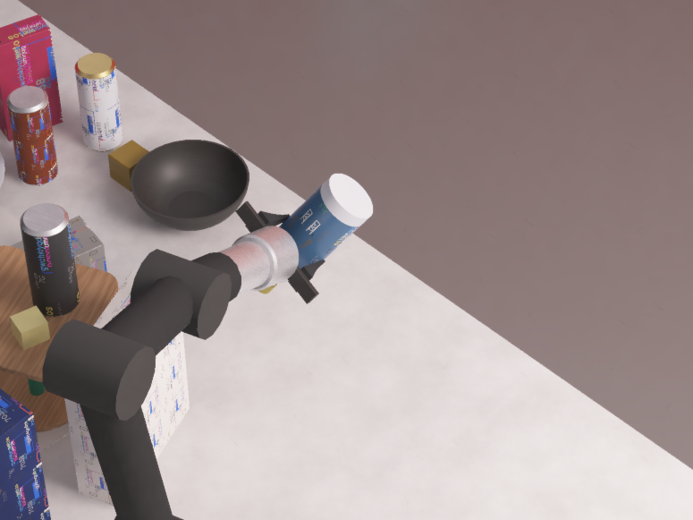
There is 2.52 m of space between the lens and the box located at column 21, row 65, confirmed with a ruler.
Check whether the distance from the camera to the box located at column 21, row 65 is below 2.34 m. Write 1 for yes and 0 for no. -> 0
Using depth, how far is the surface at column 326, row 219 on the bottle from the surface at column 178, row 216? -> 0.48 m
